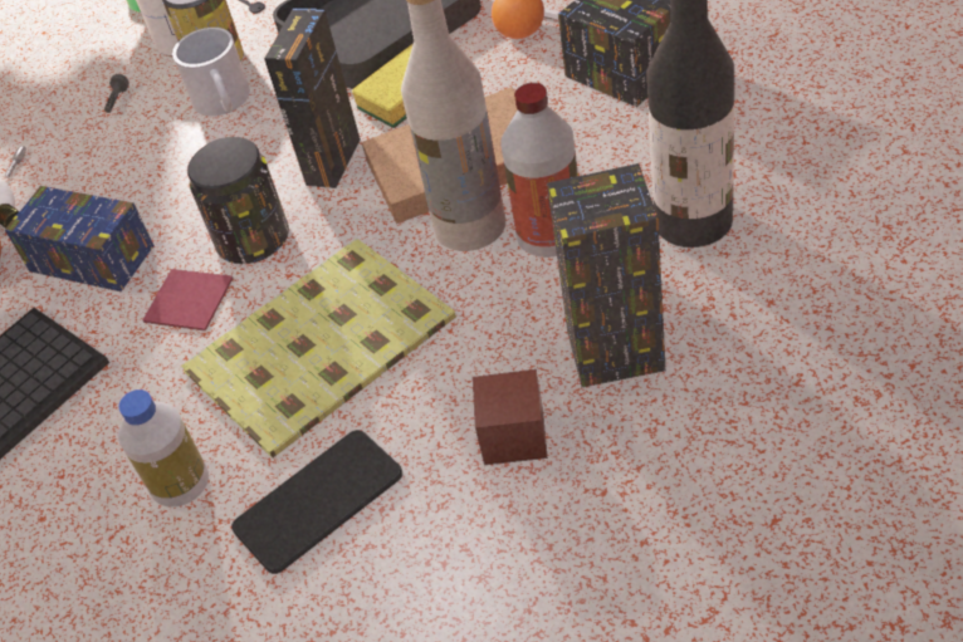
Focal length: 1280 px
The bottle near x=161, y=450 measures 6 cm across.
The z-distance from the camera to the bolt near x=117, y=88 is 160 cm.
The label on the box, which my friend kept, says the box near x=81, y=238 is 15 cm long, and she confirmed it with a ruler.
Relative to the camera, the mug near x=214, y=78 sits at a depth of 149 cm.
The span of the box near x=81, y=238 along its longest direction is 15 cm.
